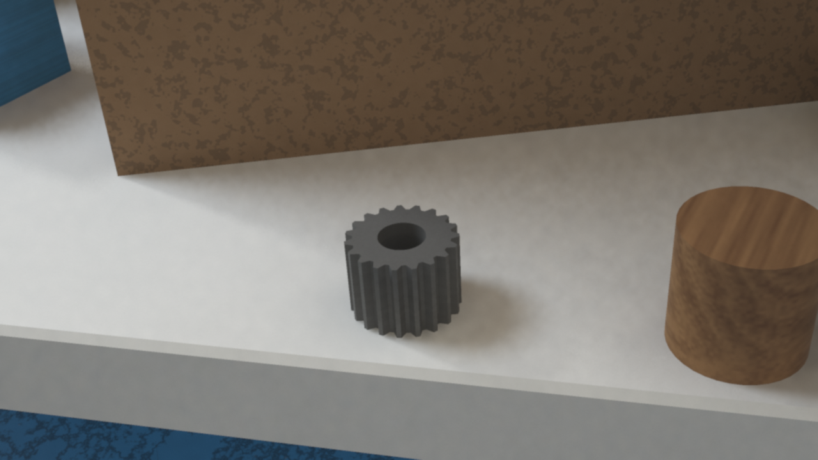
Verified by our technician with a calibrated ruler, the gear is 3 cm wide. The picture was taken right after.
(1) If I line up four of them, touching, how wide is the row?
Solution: 12 cm
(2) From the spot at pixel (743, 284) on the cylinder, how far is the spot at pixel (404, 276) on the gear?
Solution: 8.4 cm
